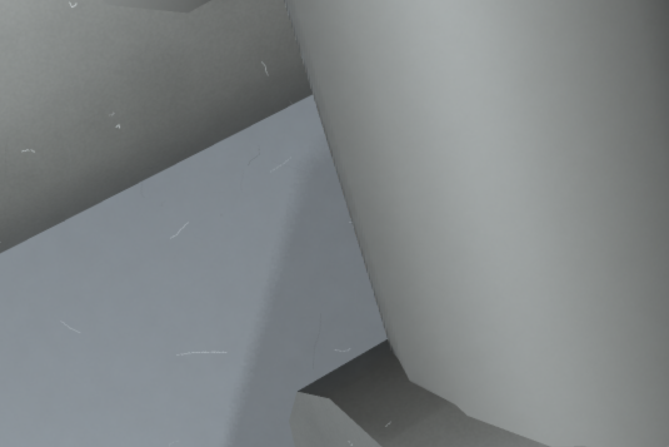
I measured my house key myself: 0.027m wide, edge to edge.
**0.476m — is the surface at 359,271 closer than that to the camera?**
No

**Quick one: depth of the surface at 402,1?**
0.29m

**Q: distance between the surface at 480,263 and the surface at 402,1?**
0.06m

